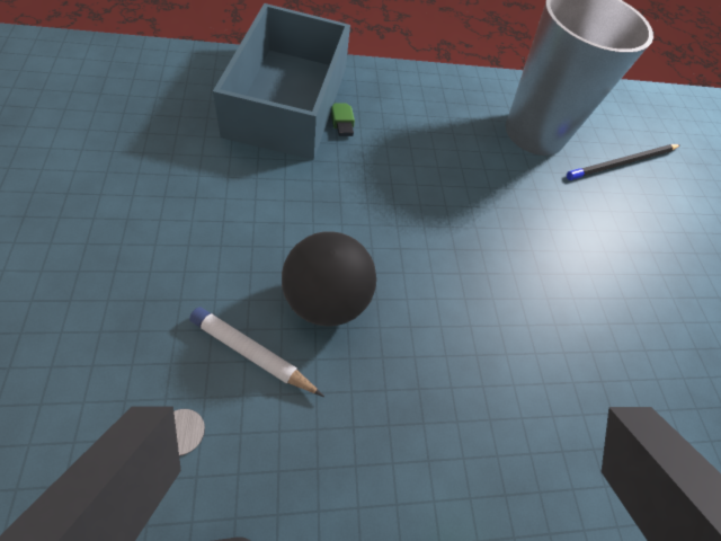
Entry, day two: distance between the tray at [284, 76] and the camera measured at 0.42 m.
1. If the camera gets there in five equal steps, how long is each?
0.084 m
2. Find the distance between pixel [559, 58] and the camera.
Approximately 0.335 m
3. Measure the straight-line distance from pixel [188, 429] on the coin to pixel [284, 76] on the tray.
Approximately 0.305 m
